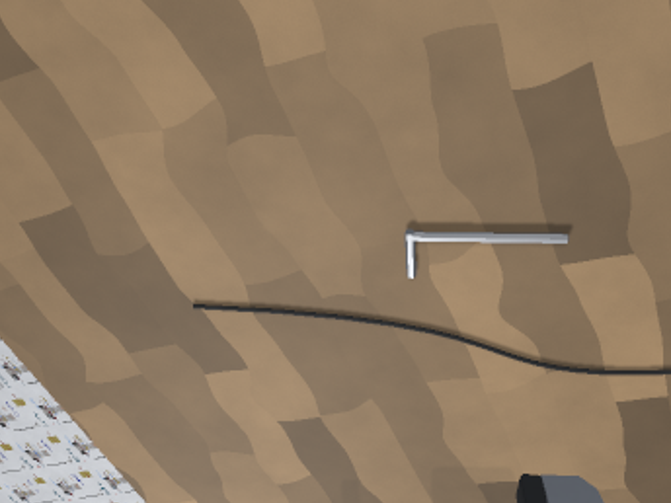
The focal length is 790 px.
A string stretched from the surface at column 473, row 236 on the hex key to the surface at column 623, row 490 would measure 26 centimeters.
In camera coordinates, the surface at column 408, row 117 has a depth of 39 centimeters.
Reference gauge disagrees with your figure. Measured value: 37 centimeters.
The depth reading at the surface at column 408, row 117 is 37 centimeters.
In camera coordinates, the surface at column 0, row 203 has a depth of 44 centimeters.
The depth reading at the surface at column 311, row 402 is 52 centimeters.
